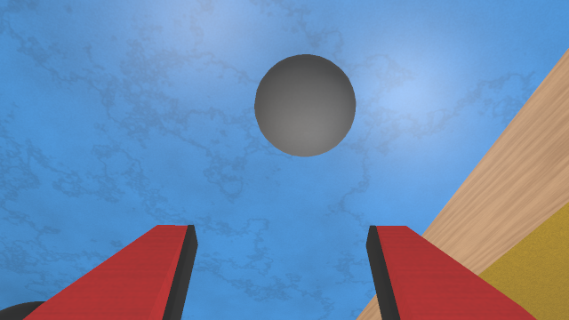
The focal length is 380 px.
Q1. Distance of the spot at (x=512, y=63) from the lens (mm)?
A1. About 159 mm.

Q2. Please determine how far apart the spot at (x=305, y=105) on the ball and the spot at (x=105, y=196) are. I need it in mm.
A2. About 136 mm.

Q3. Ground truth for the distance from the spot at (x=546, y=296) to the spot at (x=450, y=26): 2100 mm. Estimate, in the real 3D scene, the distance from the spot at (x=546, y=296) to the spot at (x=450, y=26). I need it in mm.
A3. 2100 mm.

